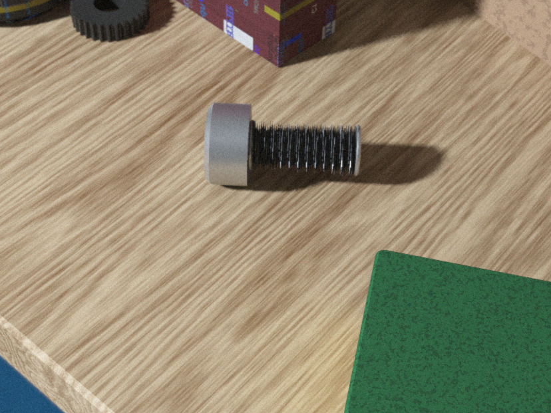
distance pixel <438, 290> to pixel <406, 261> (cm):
1.4
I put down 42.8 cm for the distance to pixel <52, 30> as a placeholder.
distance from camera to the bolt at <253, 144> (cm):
35.1
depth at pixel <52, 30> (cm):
42.7
